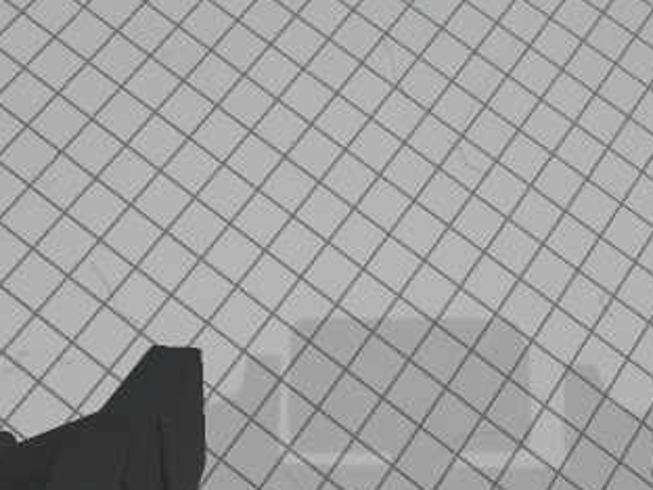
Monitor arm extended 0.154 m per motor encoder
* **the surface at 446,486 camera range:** 0.204 m
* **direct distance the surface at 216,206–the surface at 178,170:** 0.016 m
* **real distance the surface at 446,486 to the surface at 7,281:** 0.137 m
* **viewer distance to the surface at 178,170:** 0.217 m
